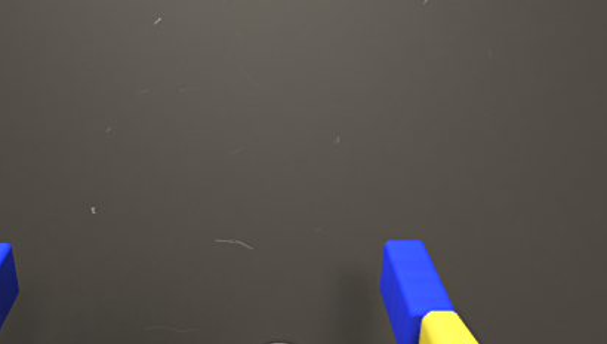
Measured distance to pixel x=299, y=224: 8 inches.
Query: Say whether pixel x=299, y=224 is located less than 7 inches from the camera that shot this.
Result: no
